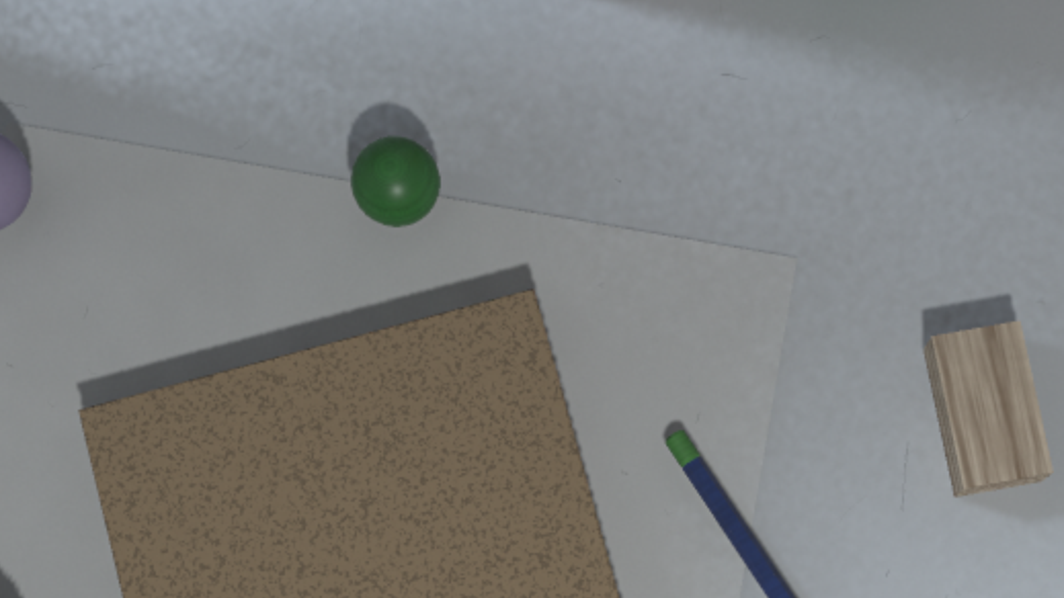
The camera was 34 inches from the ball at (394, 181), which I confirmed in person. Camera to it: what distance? That's given as 34 inches.
